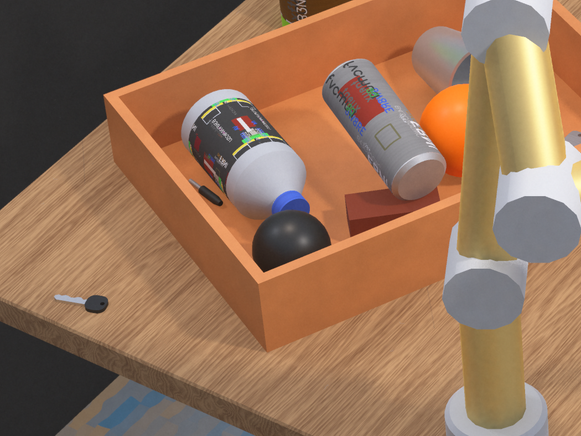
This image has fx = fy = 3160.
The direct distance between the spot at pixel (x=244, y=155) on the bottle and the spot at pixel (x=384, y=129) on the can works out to 0.12 m.
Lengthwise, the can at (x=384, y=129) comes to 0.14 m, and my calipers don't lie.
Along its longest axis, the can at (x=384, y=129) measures 0.14 m.
